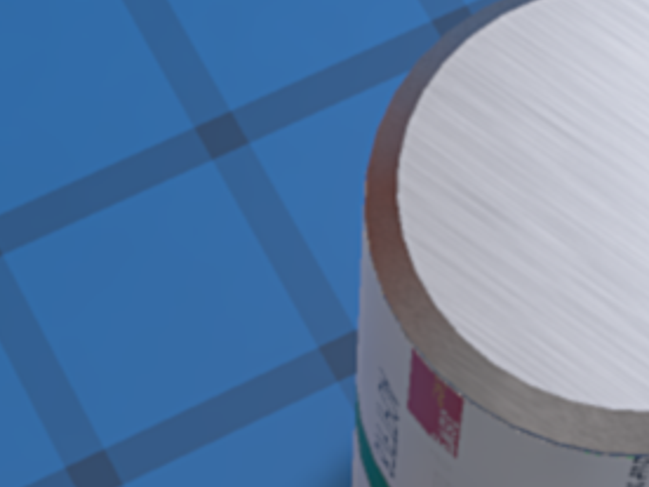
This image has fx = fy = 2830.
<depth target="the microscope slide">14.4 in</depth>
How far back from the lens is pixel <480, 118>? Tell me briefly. About 13.7 in.
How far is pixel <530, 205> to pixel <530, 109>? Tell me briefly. About 0.5 in.
